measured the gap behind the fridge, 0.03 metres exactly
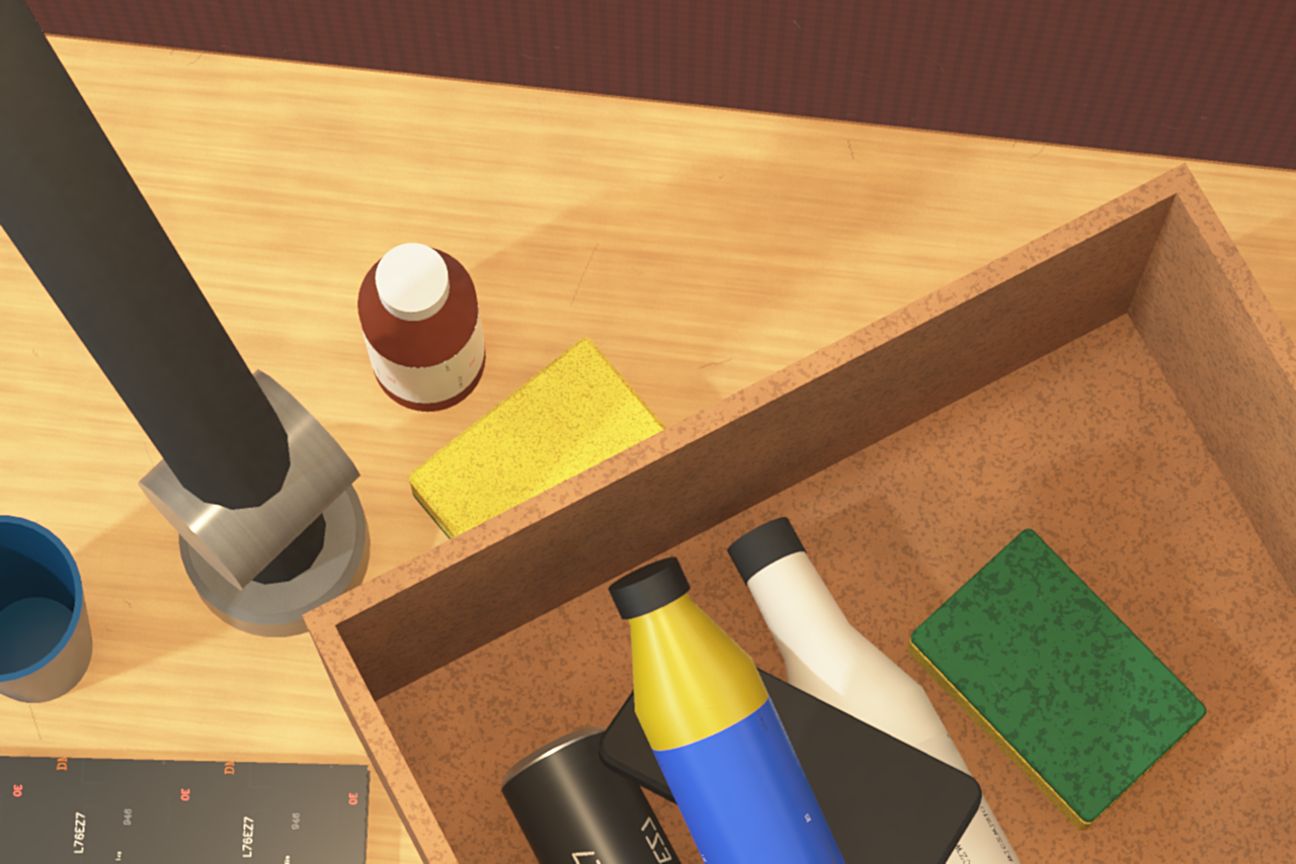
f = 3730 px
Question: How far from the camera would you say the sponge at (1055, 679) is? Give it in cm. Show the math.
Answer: Physical size: about 7.5 cm
Edge pixels: (992, 738), (1118, 617)
Size in pixels = sqrt((1118 - 992)^2 + (738 - 617)^2) = 175 px
Depth = focal length * physical size / size in pixels = 3730 * 7.5 / 175 = 159.9 cm
